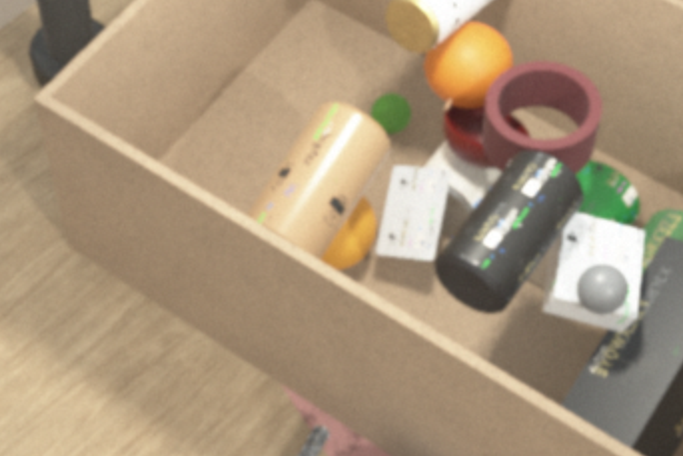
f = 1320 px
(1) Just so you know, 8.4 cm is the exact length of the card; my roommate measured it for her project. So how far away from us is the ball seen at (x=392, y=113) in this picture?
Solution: 127.8 cm.
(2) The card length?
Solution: 8.4 cm.
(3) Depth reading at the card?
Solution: 119.1 cm.
